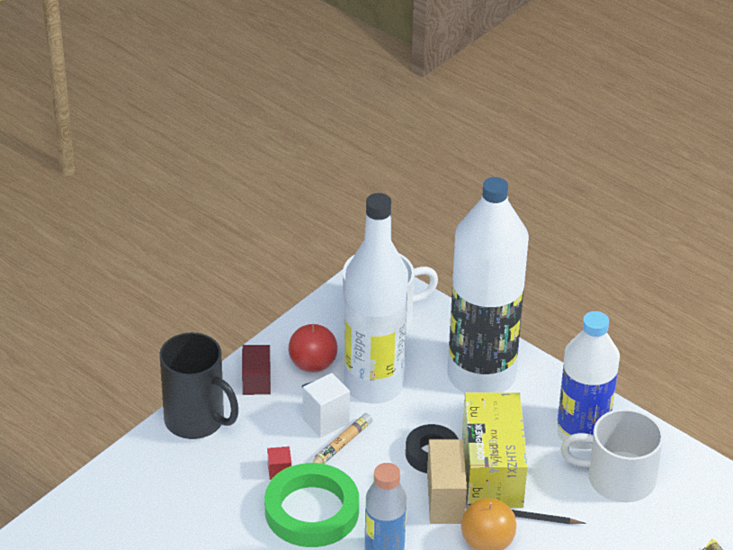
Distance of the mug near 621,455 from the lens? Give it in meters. About 2.59 meters.
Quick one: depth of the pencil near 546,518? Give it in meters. About 2.5 meters.
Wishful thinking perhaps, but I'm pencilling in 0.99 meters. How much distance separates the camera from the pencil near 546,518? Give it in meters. About 2.5 meters.
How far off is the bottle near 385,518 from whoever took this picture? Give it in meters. About 2.4 meters.
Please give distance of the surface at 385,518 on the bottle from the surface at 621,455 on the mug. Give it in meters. About 0.35 meters.
